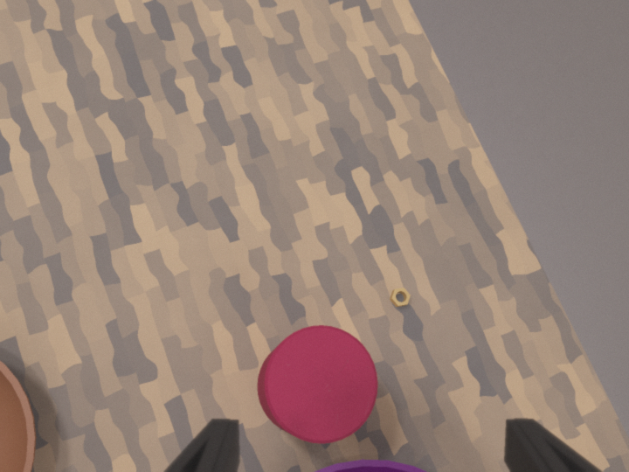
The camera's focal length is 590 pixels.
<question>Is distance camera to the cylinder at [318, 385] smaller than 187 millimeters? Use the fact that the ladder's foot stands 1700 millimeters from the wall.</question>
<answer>No</answer>
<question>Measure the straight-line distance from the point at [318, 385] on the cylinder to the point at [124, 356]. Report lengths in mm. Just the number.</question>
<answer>112</answer>
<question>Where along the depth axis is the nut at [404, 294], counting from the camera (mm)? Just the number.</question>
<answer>335</answer>
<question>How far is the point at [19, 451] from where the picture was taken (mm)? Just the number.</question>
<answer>277</answer>
